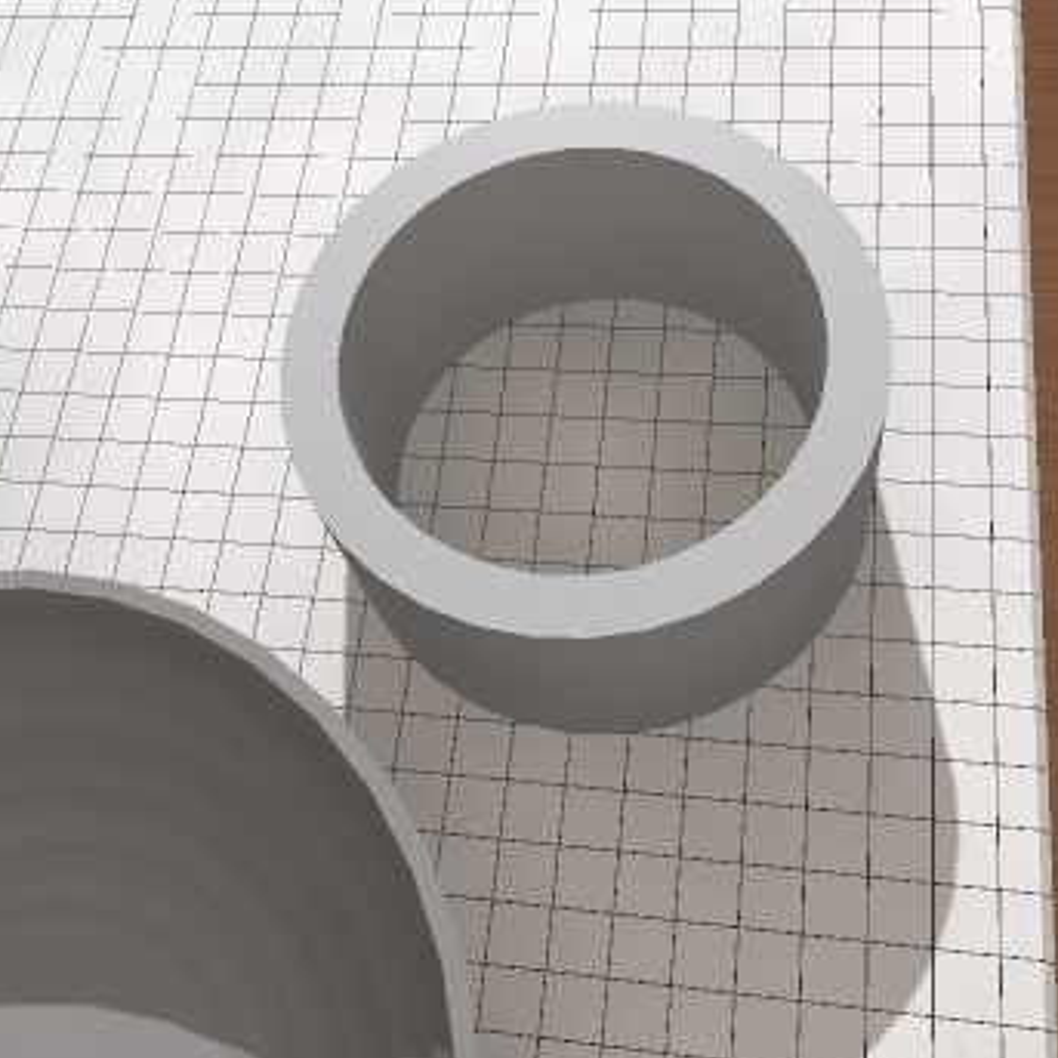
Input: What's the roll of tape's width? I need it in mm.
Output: I'd put it at 92 millimetres.
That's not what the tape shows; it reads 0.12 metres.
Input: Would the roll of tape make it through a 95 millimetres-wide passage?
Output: No
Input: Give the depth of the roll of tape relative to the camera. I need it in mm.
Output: That's 373 millimetres.
